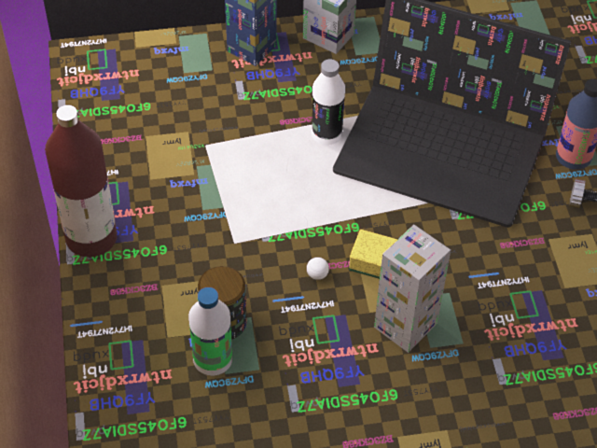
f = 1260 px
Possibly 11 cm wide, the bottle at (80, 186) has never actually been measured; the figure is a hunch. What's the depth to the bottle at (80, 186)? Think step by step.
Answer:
Actual span: about 8.4 cm
Endpoints: (54, 186), (107, 175)
Apparent span = sqrt((107 - 54)^2 + (186 - 175)^2) = 54 px
Depth = focal length * actual span / apparent span = 1260 * 8.4 / 54 = 196.0 cm
